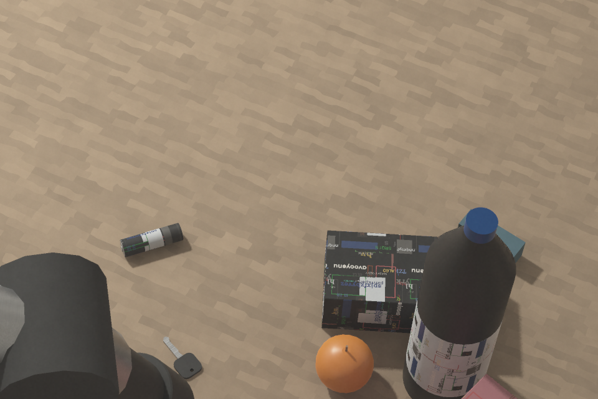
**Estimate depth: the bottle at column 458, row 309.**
139.5 centimeters.

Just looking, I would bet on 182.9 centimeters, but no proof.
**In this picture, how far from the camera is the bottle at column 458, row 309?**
139.5 centimeters.

